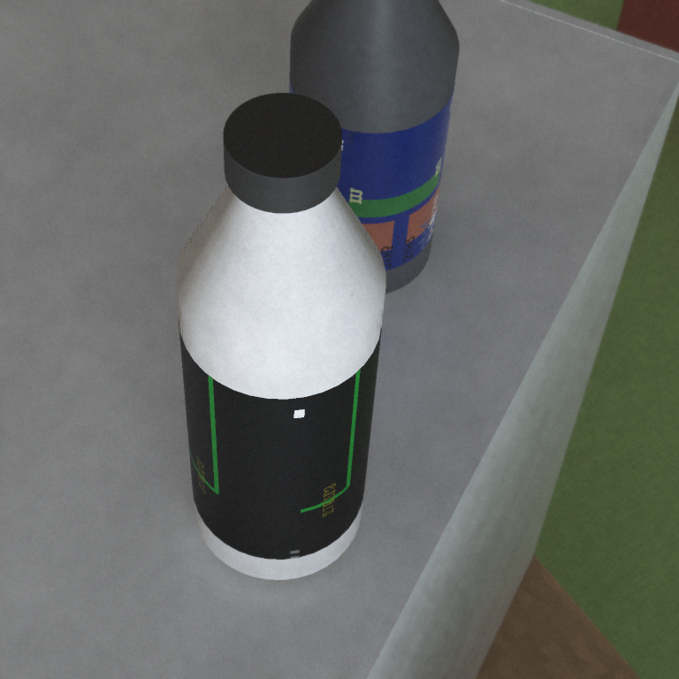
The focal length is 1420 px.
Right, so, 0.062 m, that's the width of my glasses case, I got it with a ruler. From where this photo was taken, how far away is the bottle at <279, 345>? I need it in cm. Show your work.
Physical span ≈ 5.7 cm
Edges: (181, 343), (381, 328)
Span in pixels = √((381 − 181)² + (343 − 328)²) = 201 px
Depth = focal length × physical span / span in pixels = 1420 × 5.7 / 201 = 40.3 cm
